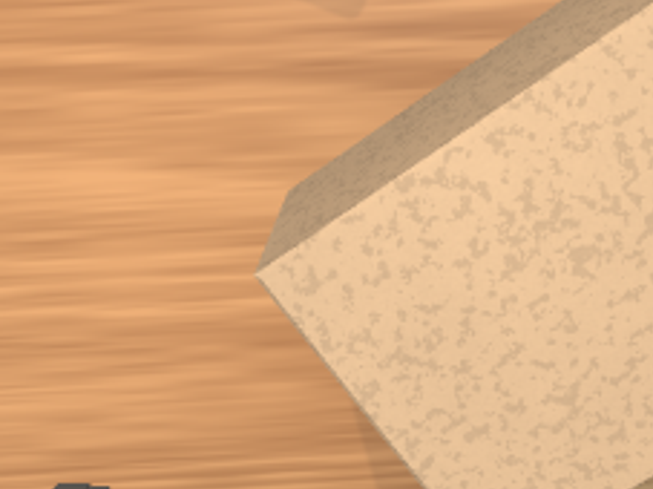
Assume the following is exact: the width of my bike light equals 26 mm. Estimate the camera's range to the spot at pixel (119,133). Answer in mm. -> 163 mm or so.
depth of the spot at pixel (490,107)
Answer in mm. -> 111 mm.
